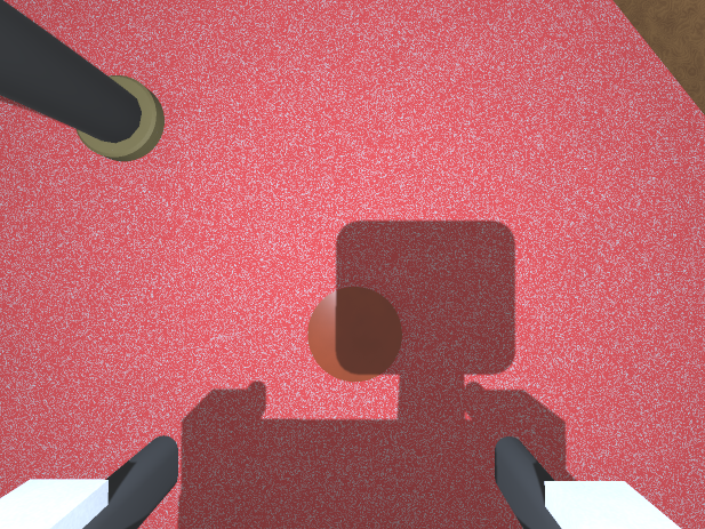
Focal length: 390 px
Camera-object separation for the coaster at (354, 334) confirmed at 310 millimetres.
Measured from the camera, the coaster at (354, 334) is 310 millimetres away.
